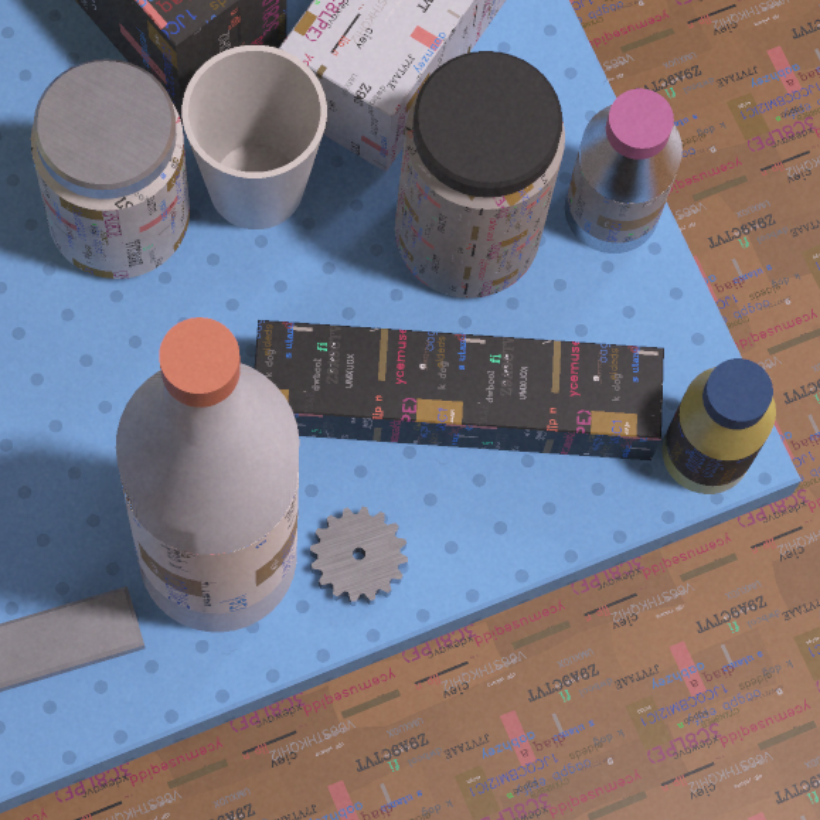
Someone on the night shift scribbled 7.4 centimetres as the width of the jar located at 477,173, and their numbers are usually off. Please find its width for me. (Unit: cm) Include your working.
Distance ≈ 119.4 cm
Opposite edges: (402, 155), (550, 192)
Span in the image = √((550 - 402)² + (192 - 155)²) = 153 px
Focal length ≈ 2630 px
Real span = distance · span in the image / focal length = 119.4 · 153 / 2630 = 6.9 cm
